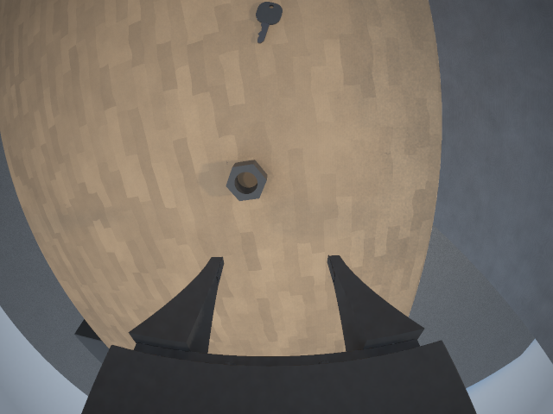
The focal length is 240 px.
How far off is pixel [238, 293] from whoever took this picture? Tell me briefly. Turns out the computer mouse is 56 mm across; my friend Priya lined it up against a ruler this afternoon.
Depth: 285 mm.
